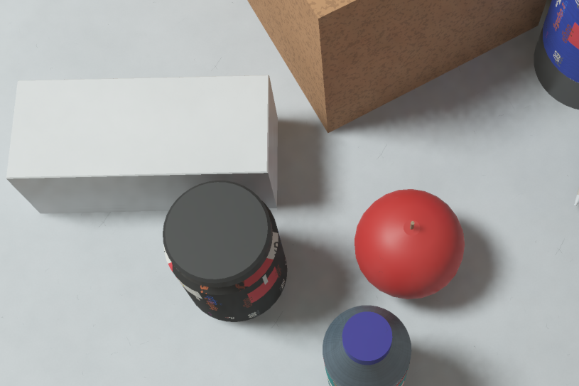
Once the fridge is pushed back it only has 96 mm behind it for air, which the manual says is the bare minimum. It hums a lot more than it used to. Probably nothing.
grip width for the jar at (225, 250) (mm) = 75
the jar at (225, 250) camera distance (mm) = 585
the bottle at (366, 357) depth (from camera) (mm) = 540
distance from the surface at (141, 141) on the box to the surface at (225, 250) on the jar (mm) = 117
